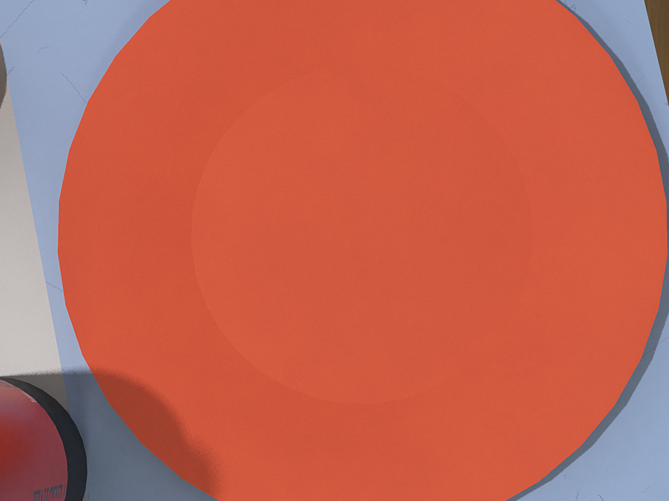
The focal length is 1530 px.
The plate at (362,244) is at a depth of 61.4 cm.
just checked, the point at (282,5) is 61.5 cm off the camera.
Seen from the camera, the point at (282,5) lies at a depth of 61.5 cm.
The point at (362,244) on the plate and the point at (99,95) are 12 cm apart.
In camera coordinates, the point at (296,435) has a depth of 60.1 cm.
